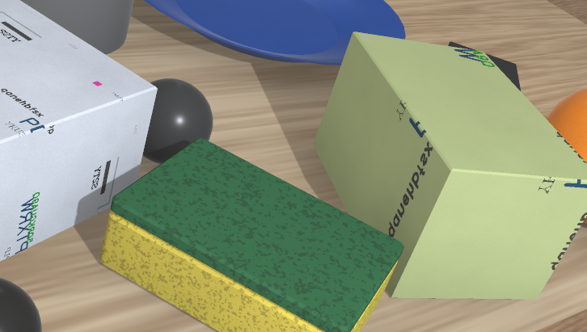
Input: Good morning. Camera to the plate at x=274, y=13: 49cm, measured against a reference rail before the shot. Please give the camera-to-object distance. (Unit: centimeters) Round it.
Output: The answer is 49cm.
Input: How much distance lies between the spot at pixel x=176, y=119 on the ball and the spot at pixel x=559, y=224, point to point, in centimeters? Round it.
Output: I get 15cm.
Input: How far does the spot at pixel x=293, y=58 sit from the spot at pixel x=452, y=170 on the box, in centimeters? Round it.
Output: Straight line: 16cm.
